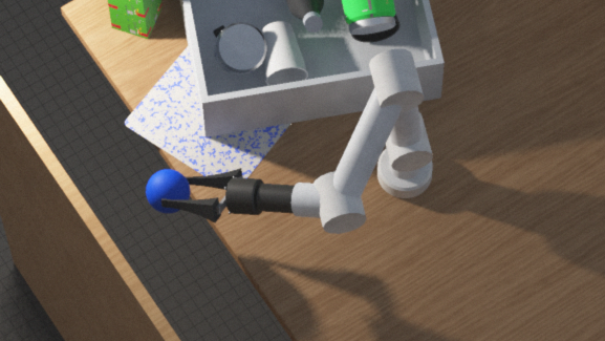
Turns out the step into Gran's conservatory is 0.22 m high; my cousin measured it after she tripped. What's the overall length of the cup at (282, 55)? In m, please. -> Roughly 0.1 m.
